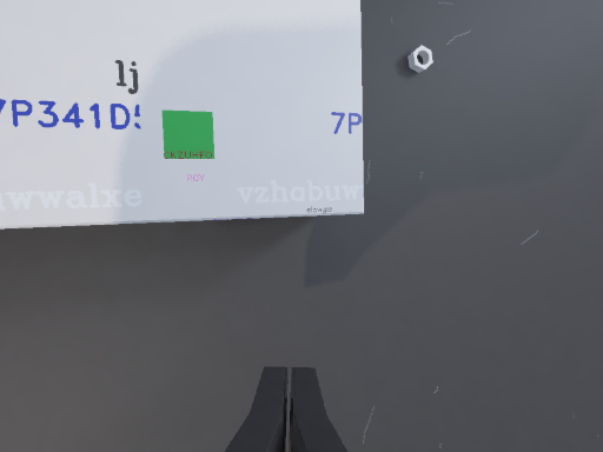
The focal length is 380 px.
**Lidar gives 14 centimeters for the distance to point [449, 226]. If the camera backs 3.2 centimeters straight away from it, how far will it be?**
17.2 centimeters

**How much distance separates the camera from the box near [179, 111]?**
8.3 centimeters

